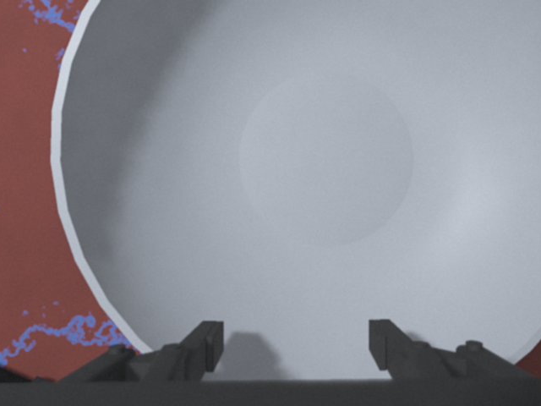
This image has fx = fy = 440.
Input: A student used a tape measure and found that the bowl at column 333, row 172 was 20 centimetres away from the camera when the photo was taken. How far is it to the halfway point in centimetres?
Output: 10 centimetres
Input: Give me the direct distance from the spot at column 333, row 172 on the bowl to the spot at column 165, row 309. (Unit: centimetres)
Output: About 9.2 centimetres
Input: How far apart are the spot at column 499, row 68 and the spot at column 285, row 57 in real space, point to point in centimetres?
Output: About 9.2 centimetres
